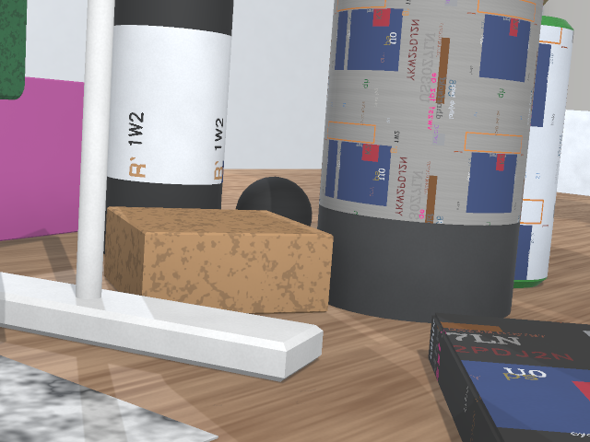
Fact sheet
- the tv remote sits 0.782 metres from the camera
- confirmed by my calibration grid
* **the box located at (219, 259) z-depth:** 0.331 metres
